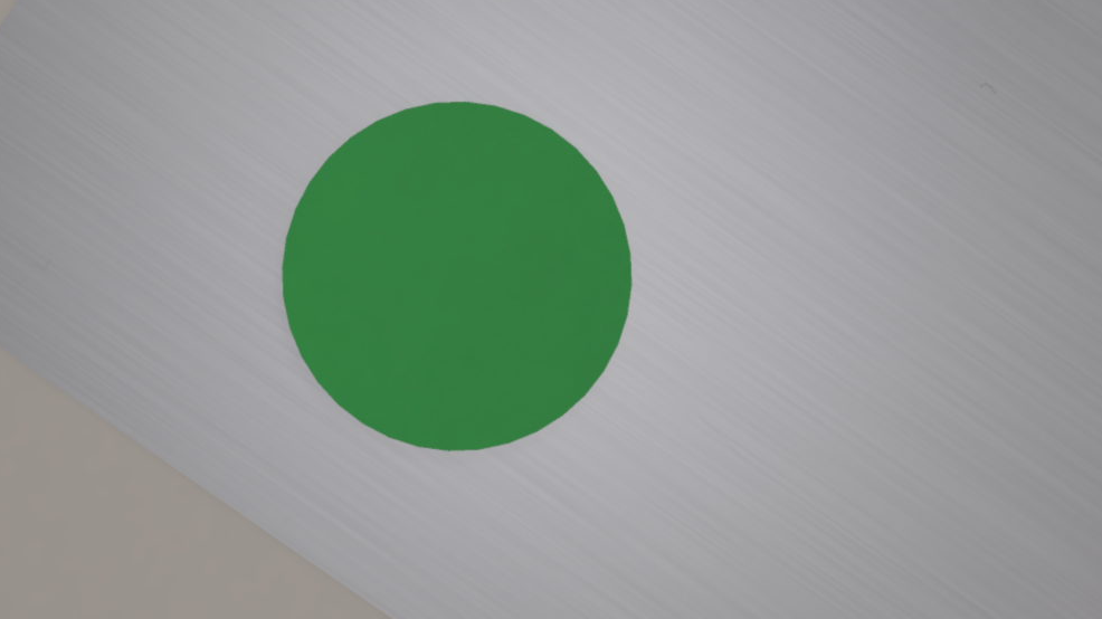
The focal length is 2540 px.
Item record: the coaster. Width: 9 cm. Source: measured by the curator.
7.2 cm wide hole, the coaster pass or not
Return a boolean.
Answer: false
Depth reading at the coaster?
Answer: 65.5 cm
